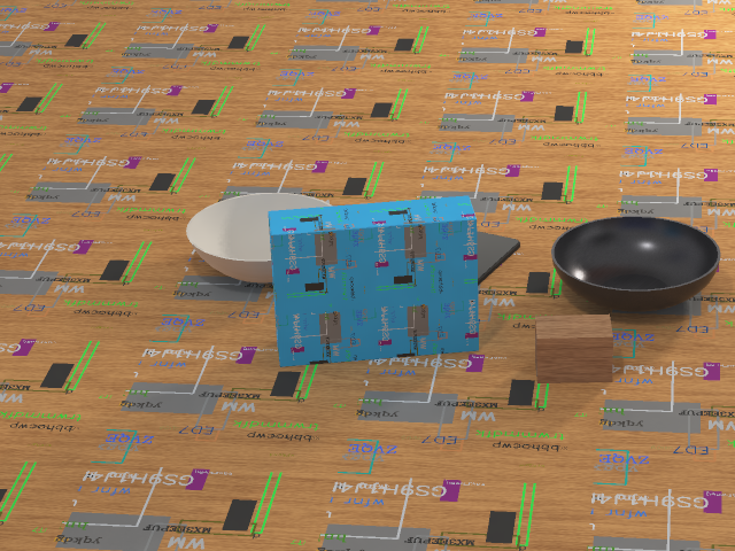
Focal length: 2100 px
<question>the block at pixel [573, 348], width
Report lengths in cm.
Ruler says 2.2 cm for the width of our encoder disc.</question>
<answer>The width of the block at pixel [573, 348] is 8 cm.</answer>
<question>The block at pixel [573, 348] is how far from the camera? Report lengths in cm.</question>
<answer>The block at pixel [573, 348] is at a depth of 222 cm.</answer>
